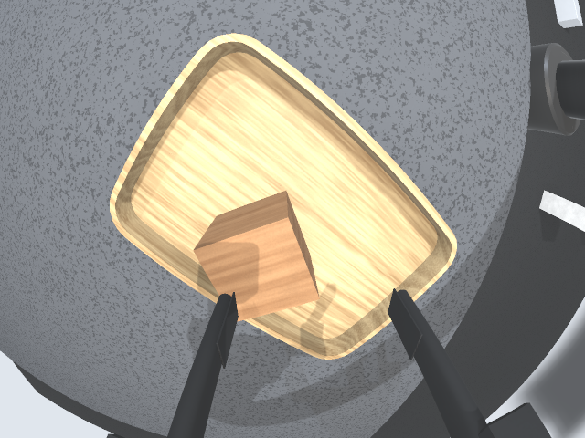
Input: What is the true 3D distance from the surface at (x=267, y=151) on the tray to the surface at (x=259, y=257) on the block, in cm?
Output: 6.3
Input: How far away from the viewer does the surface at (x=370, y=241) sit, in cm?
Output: 16.2
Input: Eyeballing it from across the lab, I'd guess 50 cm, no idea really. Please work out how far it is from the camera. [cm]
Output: 16.2
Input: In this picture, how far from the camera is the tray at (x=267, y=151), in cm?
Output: 13.9
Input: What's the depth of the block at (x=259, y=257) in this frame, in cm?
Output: 11
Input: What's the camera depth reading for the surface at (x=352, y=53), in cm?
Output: 12.2
